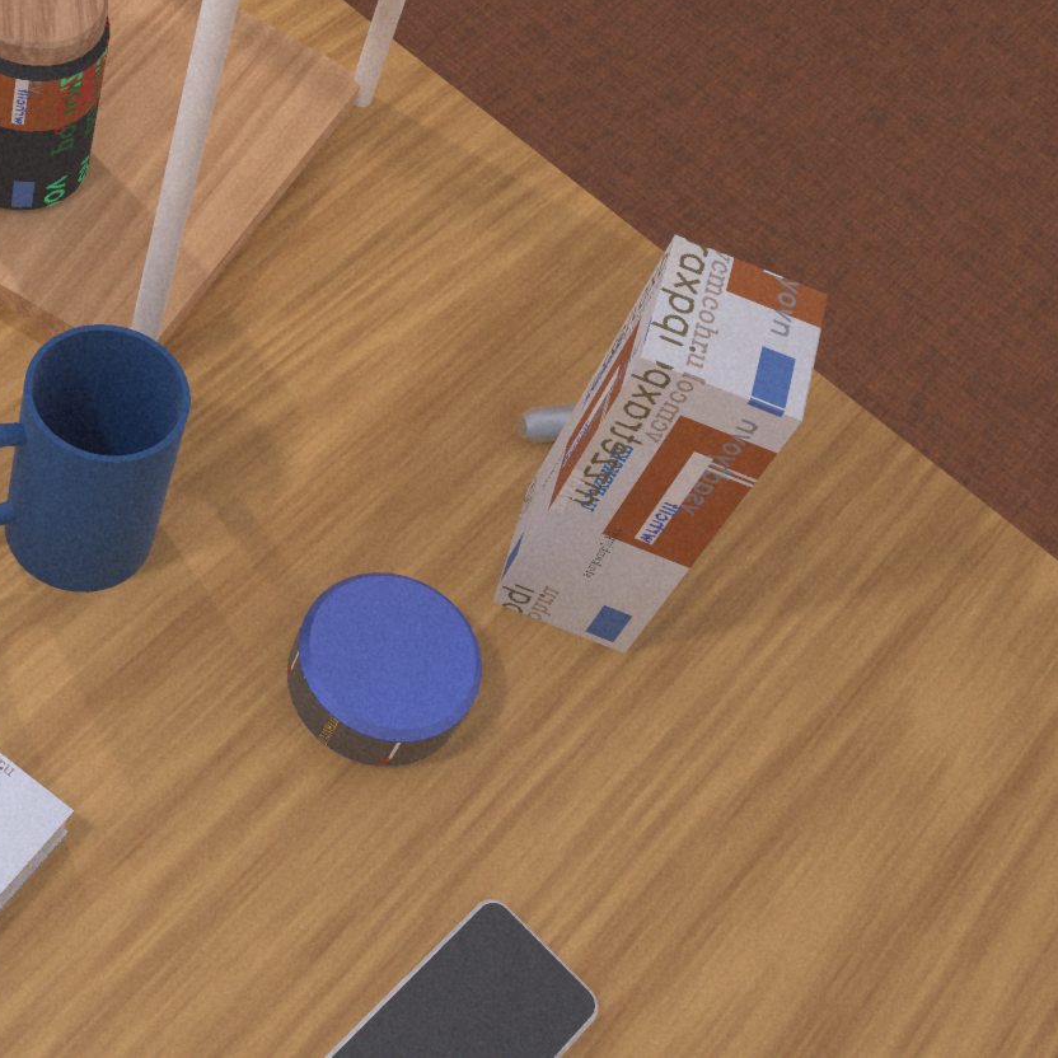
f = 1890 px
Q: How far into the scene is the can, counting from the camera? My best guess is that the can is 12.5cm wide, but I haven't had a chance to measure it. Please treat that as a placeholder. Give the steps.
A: Actual span ≈ 8.3 cm
Edges: (300, 627), (467, 711)
Apparent span = √((467 - 300)² + (711 - 627)²) = 187 px
Depth = focal length · actual span / apparent span = 1890 · 8.3 / 187 = 83.9 cm
